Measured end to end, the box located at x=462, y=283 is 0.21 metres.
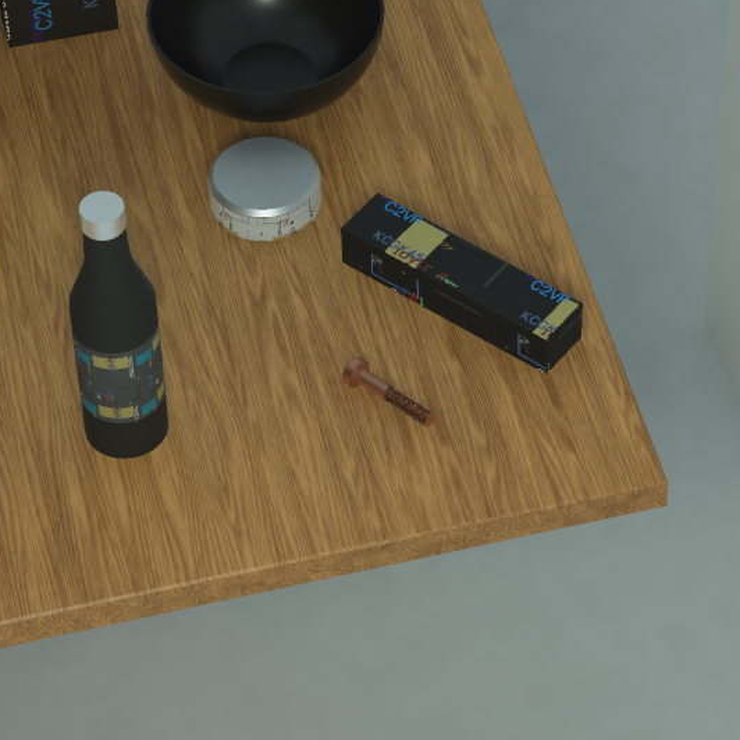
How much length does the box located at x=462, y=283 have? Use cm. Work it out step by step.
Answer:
True size ≈ 21.0 cm (given)
No estimate is needed, so the answer is 21.0 cm.
